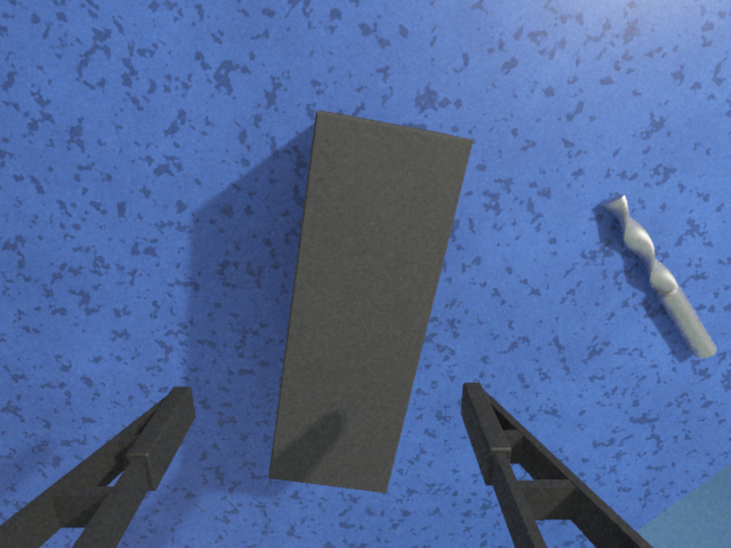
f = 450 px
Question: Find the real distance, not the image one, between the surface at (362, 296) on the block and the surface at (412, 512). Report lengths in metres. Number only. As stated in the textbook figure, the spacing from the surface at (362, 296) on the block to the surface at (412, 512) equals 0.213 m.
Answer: 0.213

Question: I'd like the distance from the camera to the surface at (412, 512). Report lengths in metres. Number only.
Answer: 0.315

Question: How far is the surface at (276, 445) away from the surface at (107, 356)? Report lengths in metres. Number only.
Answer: 0.137

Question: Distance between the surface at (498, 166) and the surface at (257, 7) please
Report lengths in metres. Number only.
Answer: 0.141

